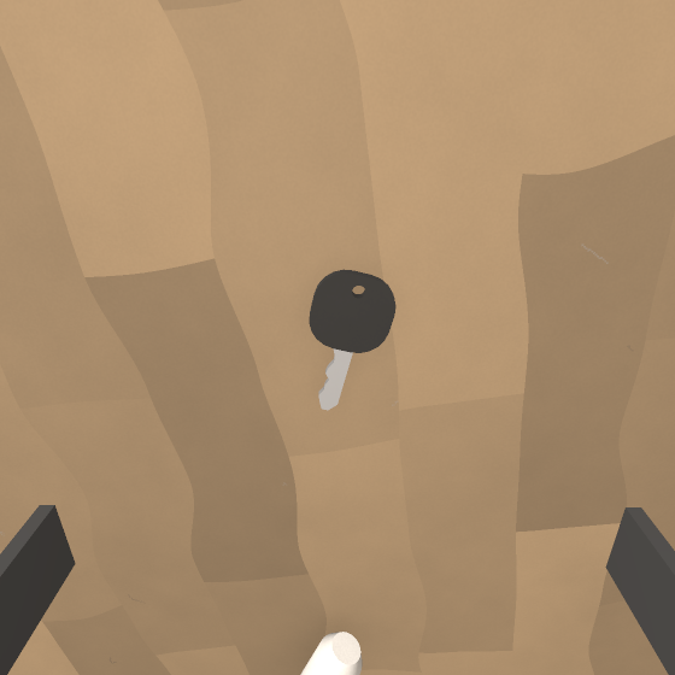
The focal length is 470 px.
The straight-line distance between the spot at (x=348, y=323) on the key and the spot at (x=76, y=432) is 10.6 centimeters.
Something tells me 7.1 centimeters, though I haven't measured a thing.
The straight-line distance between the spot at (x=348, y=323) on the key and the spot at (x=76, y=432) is 10.6 centimeters.
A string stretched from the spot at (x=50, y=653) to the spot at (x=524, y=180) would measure 28.6 centimeters.
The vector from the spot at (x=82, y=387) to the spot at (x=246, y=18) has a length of 12.2 centimeters.
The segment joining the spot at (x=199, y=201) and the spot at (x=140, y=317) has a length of 4.2 centimeters.
